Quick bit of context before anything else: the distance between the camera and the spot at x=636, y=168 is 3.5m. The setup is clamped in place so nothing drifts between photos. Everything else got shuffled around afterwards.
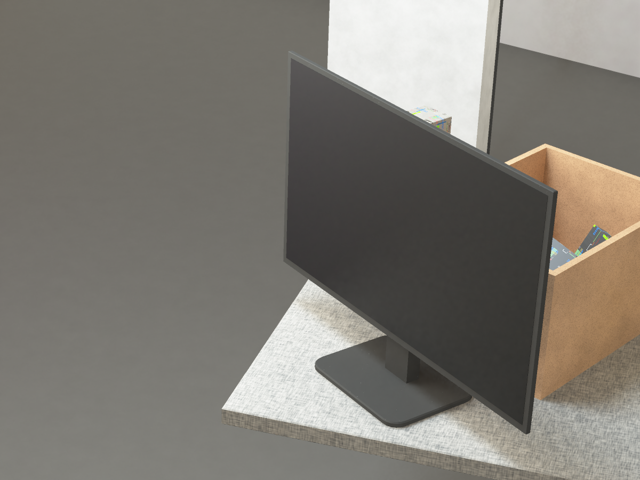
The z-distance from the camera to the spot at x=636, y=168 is 3.5m.
